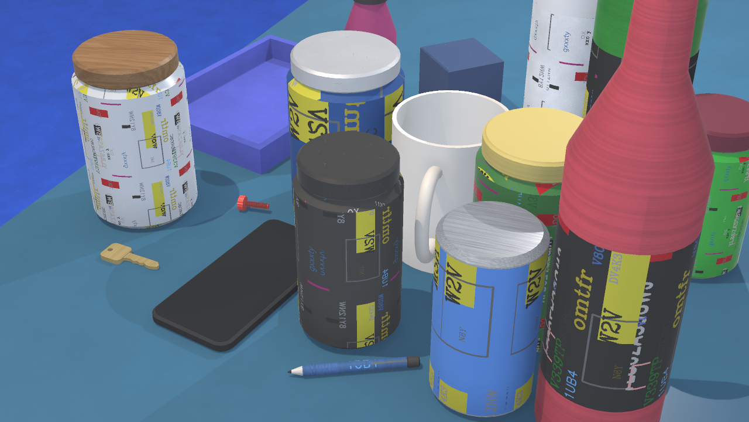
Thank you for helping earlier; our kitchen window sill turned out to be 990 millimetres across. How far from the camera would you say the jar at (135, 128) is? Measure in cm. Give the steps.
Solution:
True span: about 15.2 cm
Endpoints: (120, 31), (153, 227)
Span in the image = sqrt((153 - 120)^2 + (227 - 31)^2) = 199 px
Focal length: about 1020 px
Distance = focal length * true span / span in the image = 1020 * 15.2 / 199 = 77.9 cm
